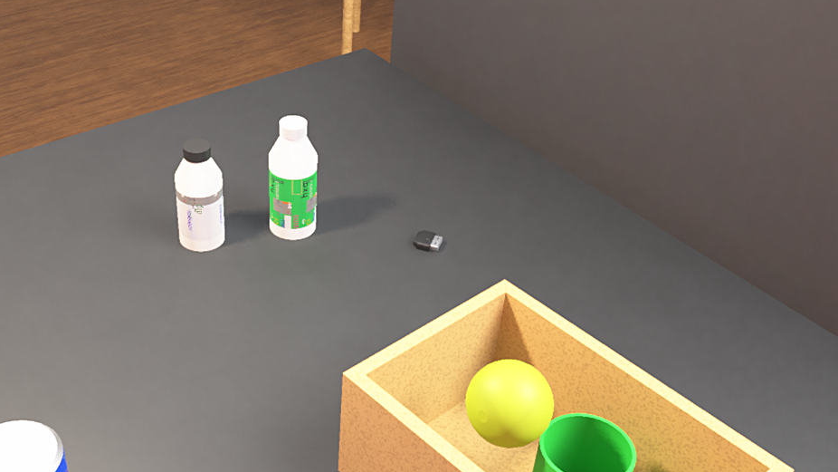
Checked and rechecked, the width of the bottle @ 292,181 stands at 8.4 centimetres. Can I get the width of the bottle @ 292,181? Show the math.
Real size: about 8.4 cm, as given
There's nothing to calculate: the width is 8.4 cm.
